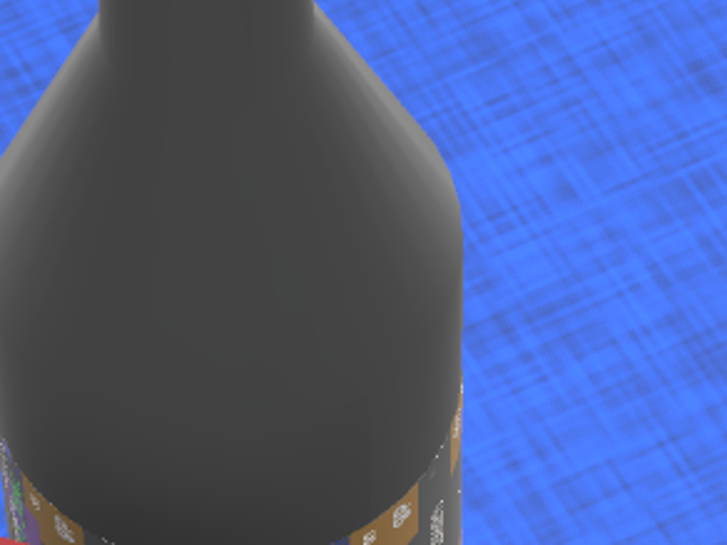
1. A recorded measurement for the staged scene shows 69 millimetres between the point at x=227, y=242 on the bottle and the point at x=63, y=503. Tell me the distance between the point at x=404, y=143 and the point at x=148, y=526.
Approx. 73 millimetres.
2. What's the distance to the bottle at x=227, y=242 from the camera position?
Approx. 756 millimetres.
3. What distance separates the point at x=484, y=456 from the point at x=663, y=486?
Approx. 35 millimetres.
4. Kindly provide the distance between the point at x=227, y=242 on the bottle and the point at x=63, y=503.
69 millimetres.
